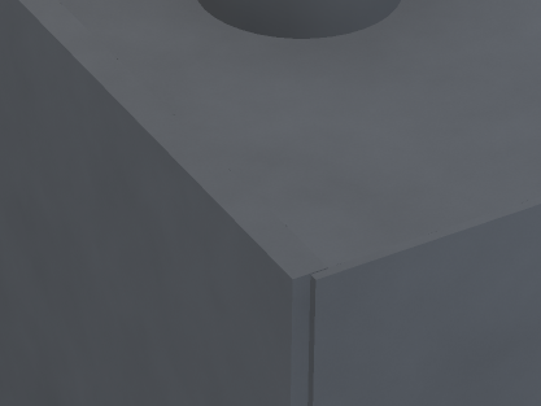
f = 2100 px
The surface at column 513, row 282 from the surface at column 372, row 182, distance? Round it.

6 centimeters

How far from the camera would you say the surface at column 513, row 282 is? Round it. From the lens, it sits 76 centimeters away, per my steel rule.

76 centimeters

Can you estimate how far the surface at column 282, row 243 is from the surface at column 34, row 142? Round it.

21 centimeters

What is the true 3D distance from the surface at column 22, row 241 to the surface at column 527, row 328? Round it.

27 centimeters

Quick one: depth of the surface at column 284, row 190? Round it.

75 centimeters

